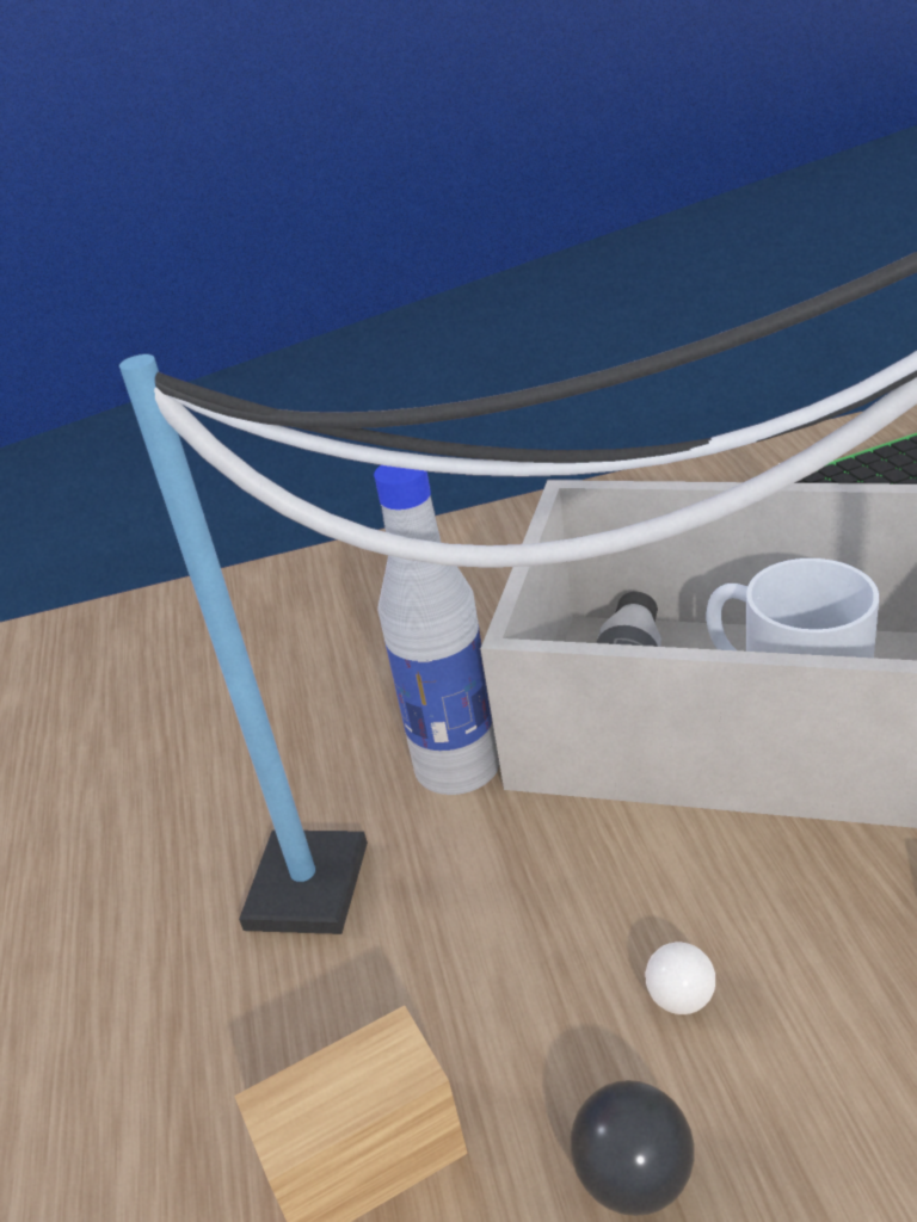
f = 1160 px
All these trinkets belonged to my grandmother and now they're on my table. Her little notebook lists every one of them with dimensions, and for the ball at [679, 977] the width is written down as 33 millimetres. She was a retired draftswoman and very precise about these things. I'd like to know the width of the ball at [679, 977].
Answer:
33 millimetres
